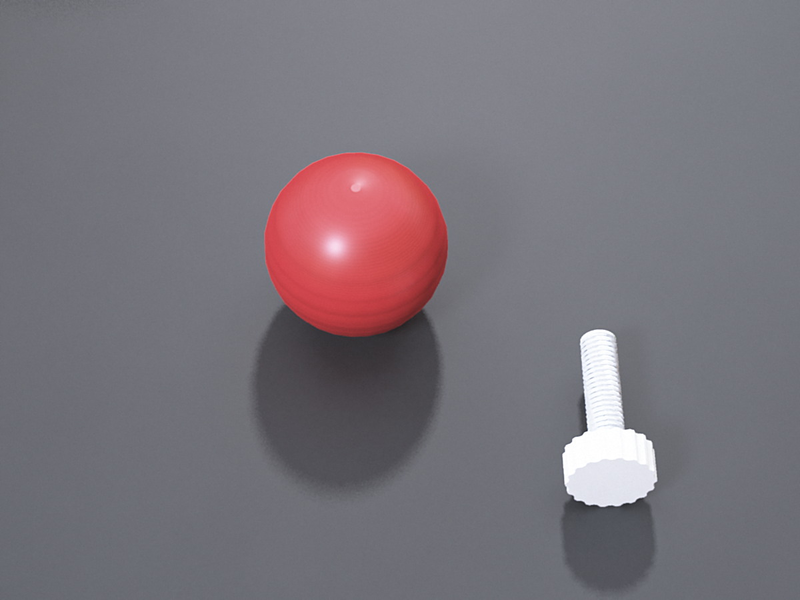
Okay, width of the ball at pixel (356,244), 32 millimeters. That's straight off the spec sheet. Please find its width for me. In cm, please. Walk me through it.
True span ≈ 3.2 cm (as stated)
There's nothing to calculate: the width is 3.2 cm.
